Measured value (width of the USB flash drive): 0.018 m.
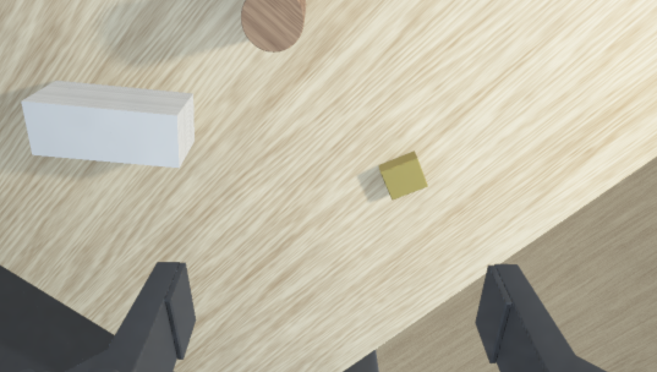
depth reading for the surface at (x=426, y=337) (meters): 1.733
